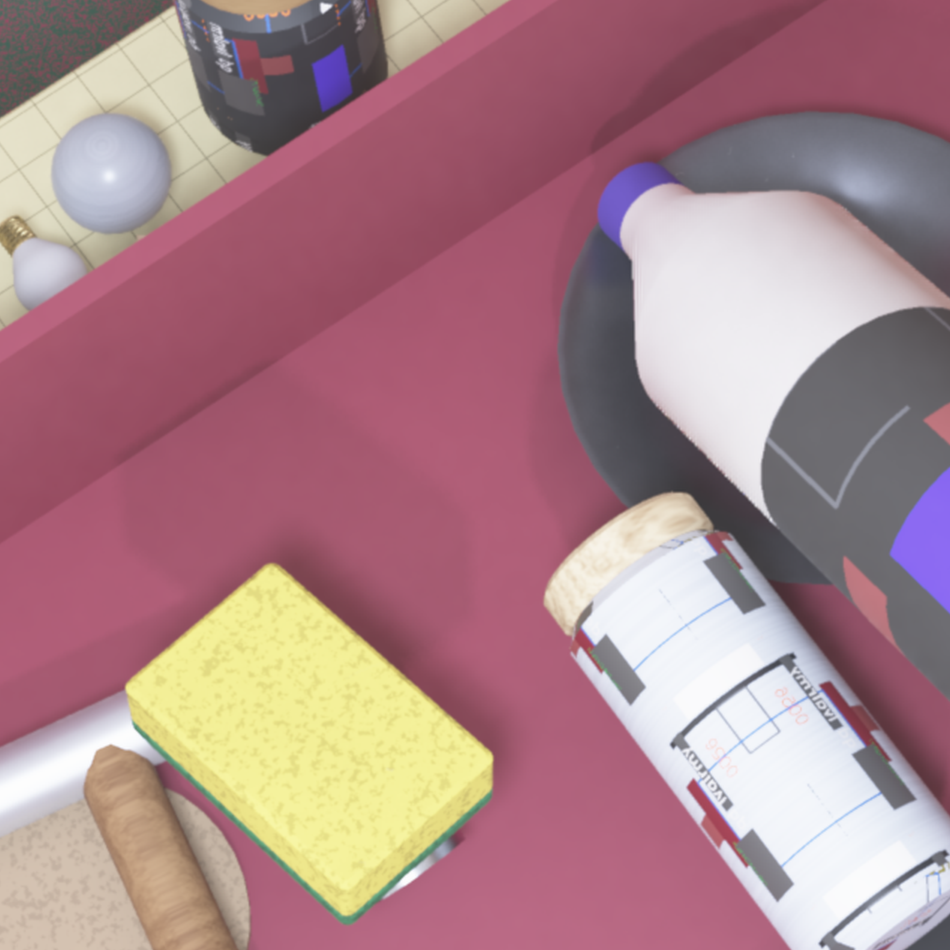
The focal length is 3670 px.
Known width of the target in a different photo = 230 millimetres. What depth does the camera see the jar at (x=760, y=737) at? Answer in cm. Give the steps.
True size: about 6.1 cm
Edge pixels: (677, 795), (838, 674)
Size in the image = sqrt((838 - 677)^2 + (795 - 674)^2) = 201 px
Depth = focal length * true size / size in the image = 3670 * 6.1 / 201 = 111.4 cm
